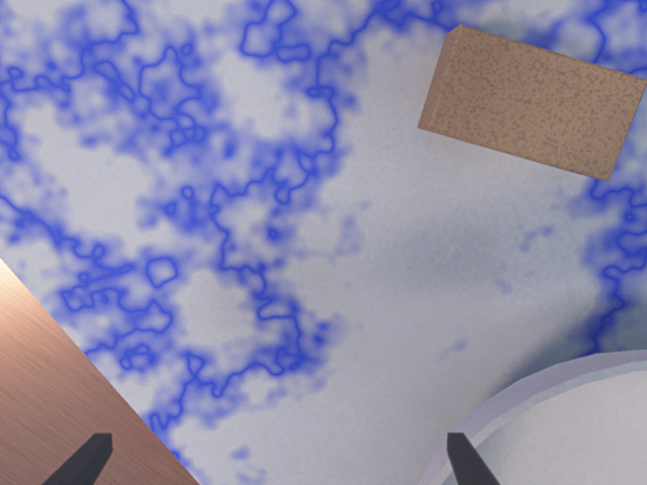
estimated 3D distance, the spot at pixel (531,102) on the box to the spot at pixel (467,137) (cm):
2.2
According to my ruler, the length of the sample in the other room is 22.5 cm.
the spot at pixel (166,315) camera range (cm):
21.7
